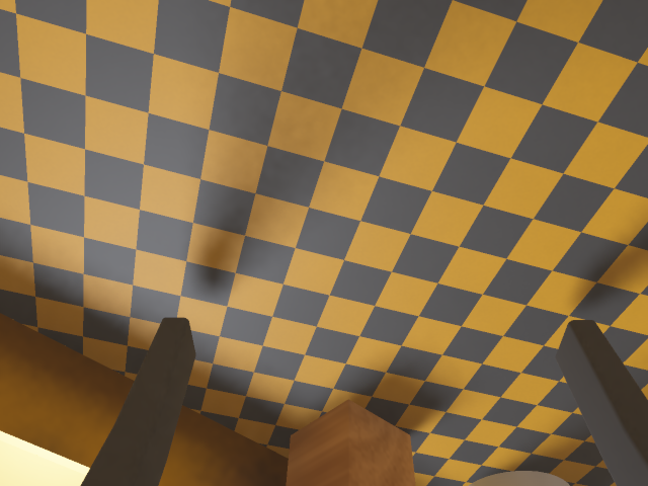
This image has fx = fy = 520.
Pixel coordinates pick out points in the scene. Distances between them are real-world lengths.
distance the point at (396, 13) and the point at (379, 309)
roughly 74 millimetres
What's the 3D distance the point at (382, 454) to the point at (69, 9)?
139 millimetres or so.
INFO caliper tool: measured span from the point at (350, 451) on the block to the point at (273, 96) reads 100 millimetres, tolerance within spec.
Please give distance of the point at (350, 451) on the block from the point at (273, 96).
You said it's 100 millimetres.
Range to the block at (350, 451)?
That's 147 millimetres.
